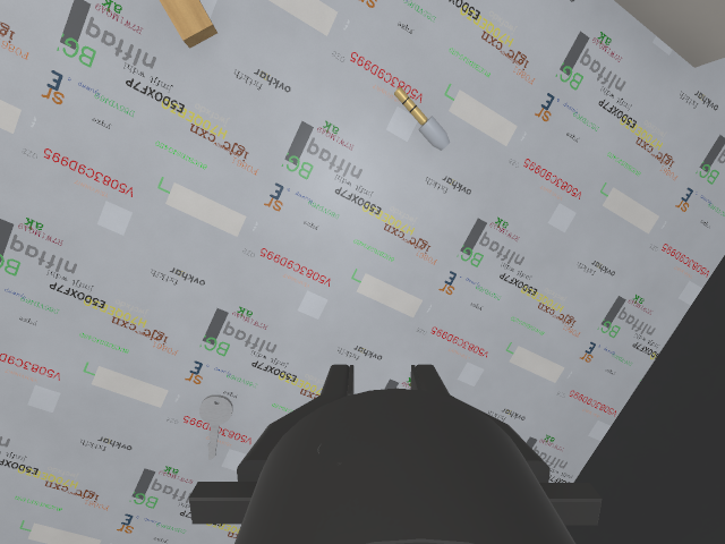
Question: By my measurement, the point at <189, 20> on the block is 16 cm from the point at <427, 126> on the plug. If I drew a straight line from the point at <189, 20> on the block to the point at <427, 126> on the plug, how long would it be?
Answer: 16 cm, going by the figure you gave.

